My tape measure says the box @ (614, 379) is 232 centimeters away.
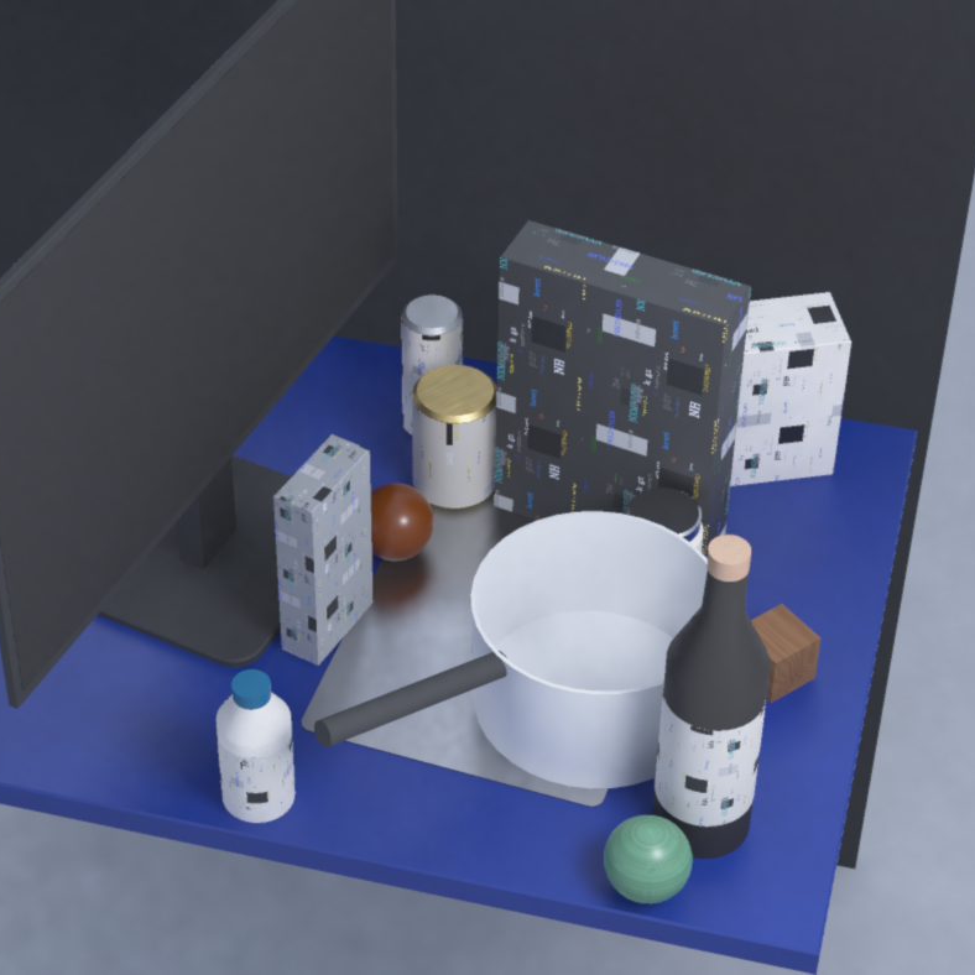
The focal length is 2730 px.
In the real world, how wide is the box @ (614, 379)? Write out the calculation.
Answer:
Depth ~ 232.0 cm (given)
Edges: (497, 377), (737, 402)
Span in the image = sqrt((737 - 497)**2 + (402 - 377)**2) = 241 px
Actual span = depth * span in the image / focal length = 232.0 * 241 / 2730 = 20.5 cm
